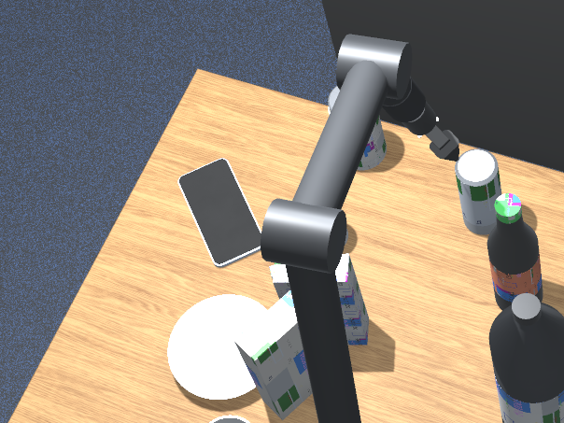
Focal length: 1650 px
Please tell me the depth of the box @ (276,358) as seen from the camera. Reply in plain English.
The box @ (276,358) sits about 6.3ft away.
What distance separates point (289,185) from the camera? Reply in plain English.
It's about 7.2ft away.
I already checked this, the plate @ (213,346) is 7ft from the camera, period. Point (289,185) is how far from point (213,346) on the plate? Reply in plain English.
I get 0.8ft.
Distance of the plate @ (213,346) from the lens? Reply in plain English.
The answer is 7ft.
